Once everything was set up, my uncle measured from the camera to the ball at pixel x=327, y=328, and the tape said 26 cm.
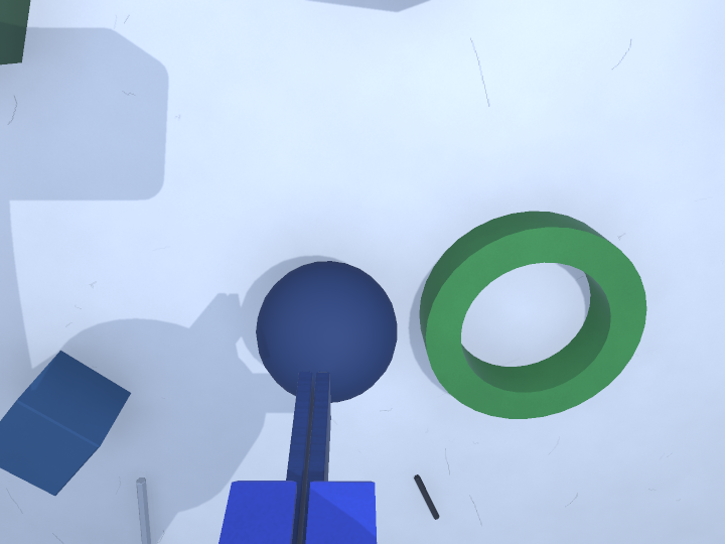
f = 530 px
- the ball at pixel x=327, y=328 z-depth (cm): 26
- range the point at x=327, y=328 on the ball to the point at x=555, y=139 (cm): 16.8
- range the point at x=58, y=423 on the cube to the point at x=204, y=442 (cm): 10.4
